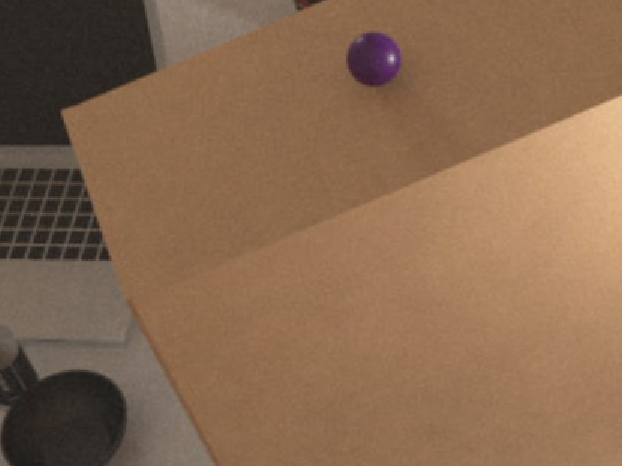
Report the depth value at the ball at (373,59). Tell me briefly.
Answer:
The ball at (373,59) sits about 2.57 m away.
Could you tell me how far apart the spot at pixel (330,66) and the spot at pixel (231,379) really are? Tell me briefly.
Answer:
Estimated: 0.26 m.
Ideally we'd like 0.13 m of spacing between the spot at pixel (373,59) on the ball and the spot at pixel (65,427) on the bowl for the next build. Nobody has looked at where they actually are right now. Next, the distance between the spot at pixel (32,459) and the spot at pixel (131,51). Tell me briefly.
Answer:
I'd say 0.42 m.
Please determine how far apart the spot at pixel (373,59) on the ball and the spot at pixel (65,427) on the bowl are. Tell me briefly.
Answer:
0.7 m
